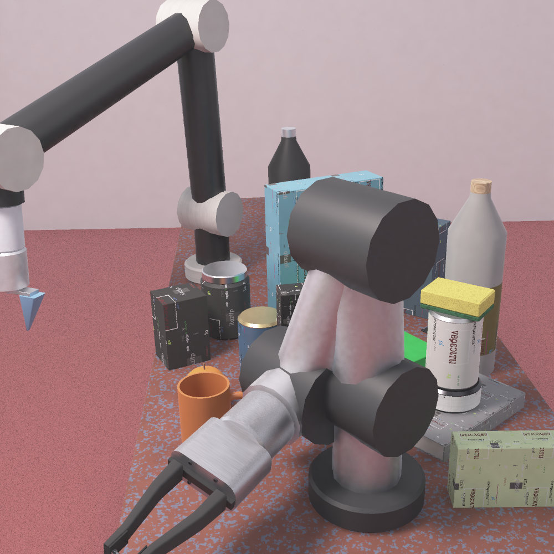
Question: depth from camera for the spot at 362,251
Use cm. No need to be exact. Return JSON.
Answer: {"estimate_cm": 72}

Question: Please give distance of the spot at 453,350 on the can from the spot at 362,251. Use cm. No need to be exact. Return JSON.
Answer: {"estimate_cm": 36}

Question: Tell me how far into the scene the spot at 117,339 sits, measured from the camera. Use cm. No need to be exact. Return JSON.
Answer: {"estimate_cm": 283}

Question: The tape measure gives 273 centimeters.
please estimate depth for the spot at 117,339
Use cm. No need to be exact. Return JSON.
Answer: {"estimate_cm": 273}

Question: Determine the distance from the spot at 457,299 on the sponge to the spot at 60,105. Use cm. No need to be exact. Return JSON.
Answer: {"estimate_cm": 64}

